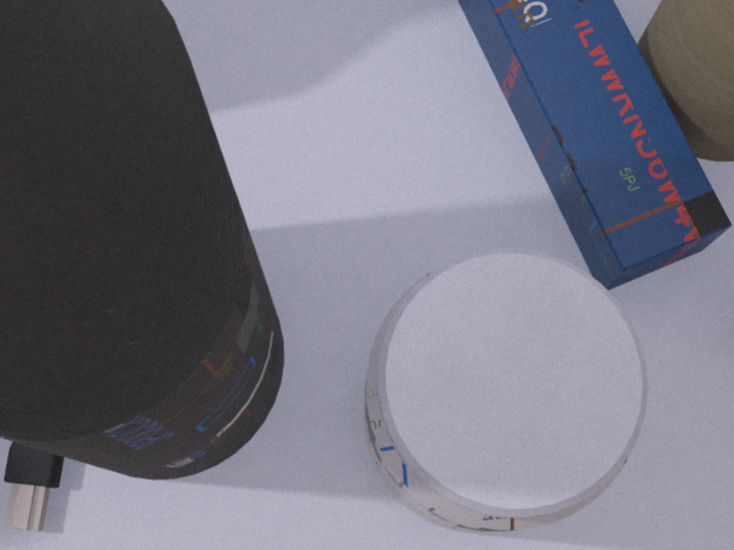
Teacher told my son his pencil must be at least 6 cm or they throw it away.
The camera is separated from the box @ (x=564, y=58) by 40.1 cm.
